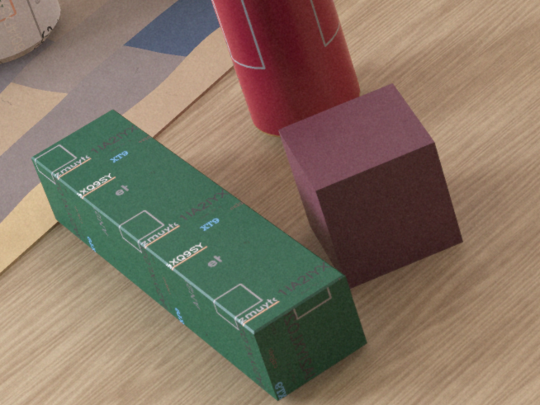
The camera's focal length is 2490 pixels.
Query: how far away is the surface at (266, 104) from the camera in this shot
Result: 114.6 centimetres
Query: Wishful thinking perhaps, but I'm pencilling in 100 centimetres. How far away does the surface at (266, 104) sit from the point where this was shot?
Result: 114.6 centimetres
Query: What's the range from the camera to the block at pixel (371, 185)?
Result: 103.2 centimetres
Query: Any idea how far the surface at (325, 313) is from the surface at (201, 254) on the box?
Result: 6.6 centimetres
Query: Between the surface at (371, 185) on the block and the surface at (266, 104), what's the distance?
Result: 12.8 centimetres
